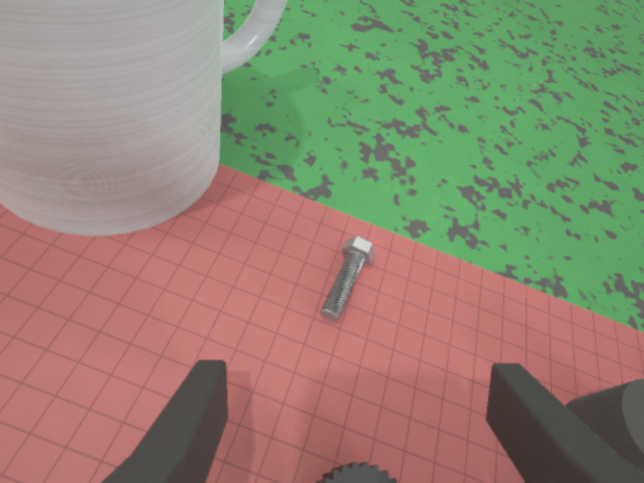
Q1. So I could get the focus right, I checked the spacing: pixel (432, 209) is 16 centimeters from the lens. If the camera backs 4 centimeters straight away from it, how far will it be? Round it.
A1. 20 centimeters

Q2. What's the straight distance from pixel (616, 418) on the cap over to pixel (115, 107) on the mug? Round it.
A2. 14 centimeters

